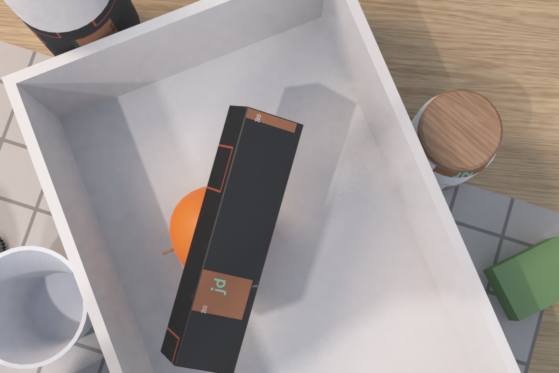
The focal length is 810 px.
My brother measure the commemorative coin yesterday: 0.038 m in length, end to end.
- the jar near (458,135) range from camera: 0.601 m
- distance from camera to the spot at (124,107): 0.701 m
